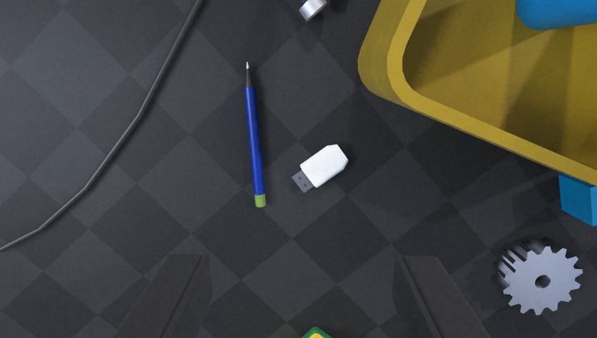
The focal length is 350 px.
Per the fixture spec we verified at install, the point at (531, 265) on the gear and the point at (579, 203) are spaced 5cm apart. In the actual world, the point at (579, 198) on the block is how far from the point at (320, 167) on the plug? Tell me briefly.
16.5cm
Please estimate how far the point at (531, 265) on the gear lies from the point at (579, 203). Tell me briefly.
5cm
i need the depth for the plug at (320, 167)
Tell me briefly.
The depth is 22.5cm.
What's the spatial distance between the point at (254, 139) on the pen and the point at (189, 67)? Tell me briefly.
It comes to 5.8cm.
